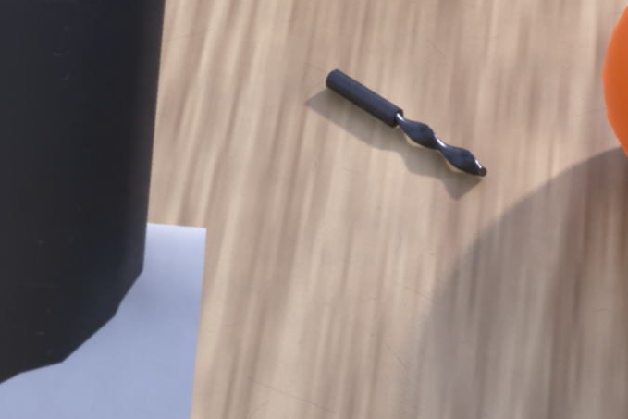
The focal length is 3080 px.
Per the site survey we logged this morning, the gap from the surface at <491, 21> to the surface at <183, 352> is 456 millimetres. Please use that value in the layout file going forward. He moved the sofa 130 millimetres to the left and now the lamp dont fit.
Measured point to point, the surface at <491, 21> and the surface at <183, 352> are 456 millimetres apart.
